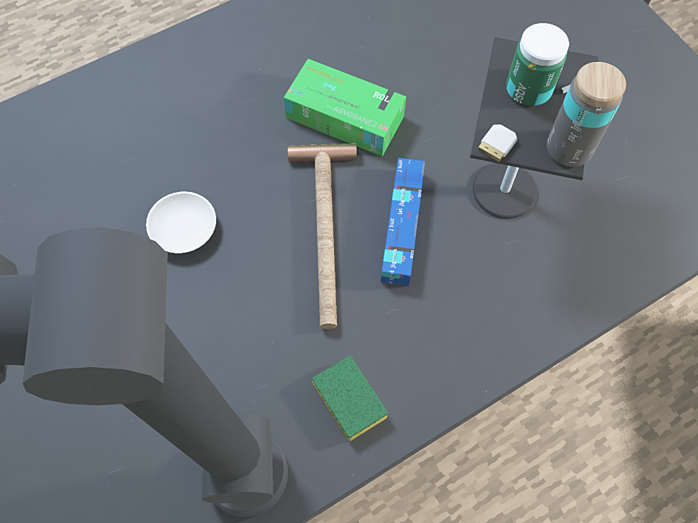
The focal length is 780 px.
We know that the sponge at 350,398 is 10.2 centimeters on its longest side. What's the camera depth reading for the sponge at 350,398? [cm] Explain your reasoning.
Actual size = 10.2 cm (as stated)
Opposite edges: (330, 367), (369, 428)
Size in the image = √((369 − 330)² + (428 − 367)²) = 72 px
Depth = focal length × actual size ÷ size in the image = 780 × 10.2 ÷ 72 = 110.5 cm
